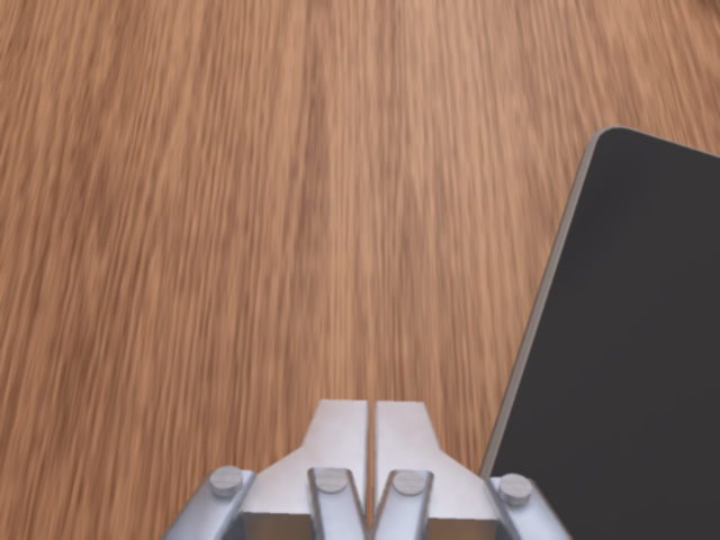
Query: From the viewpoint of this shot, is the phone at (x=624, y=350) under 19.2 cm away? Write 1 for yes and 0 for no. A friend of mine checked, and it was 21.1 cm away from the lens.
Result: 0
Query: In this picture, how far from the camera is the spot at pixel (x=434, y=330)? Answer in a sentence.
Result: In camera coordinates, the spot at pixel (x=434, y=330) has a depth of 22.5 cm.
